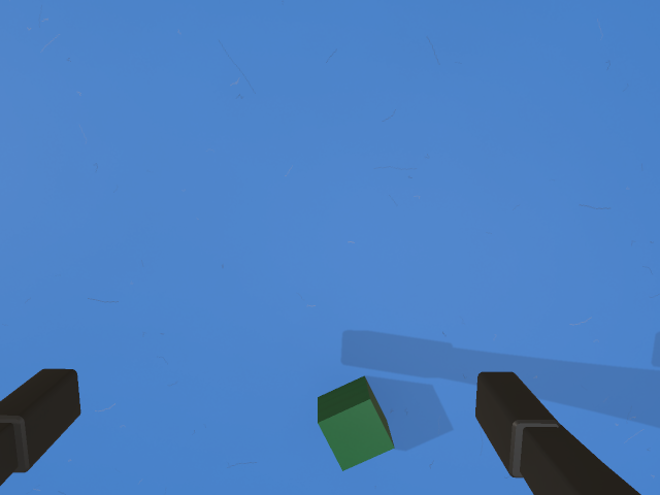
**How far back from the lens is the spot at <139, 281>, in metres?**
0.168 m.

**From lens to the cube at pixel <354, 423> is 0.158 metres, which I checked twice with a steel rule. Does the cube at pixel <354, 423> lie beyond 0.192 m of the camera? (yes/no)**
No.

